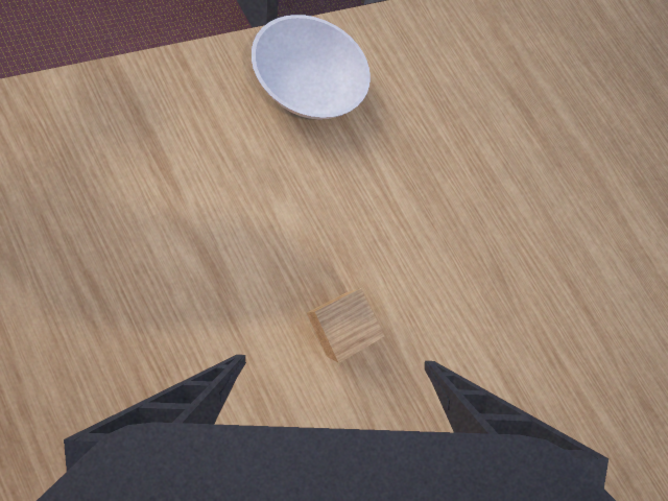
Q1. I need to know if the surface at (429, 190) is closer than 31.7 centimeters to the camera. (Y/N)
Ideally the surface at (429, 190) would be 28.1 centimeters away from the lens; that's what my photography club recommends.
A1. Y

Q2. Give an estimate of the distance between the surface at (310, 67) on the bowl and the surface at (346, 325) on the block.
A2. ~22 centimeters

